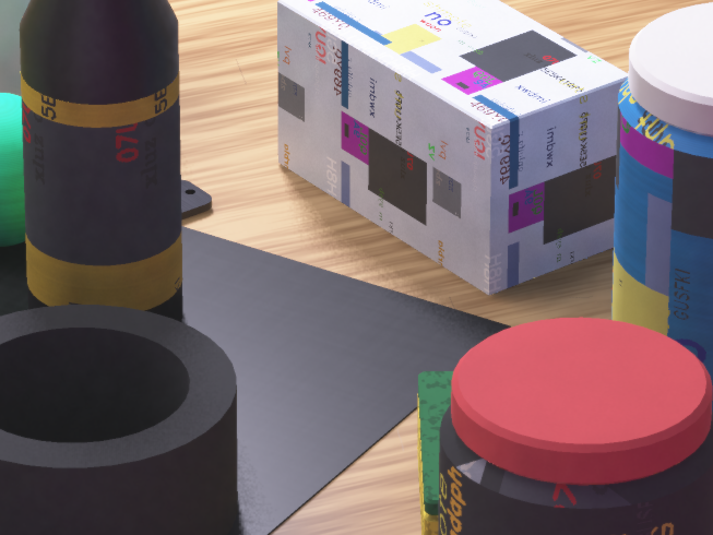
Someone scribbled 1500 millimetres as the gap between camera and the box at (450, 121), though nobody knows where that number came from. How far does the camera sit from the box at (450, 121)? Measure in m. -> 1.92
